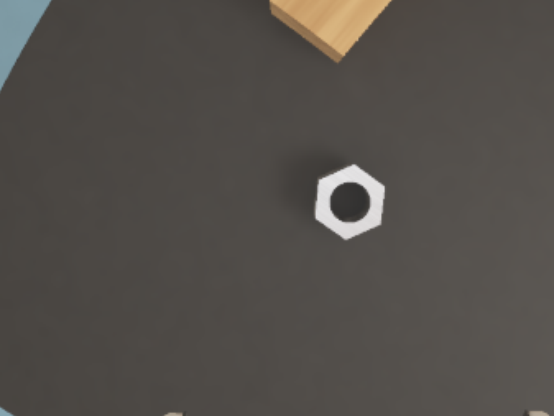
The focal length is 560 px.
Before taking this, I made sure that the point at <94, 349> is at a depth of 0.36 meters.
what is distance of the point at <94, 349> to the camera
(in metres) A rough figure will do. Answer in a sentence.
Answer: In camera coordinates, the point at <94, 349> has a depth of 0.36 meters.
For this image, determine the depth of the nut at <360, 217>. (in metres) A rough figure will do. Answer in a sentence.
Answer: Seen from the camera, the nut at <360, 217> lies at a depth of 0.33 meters.
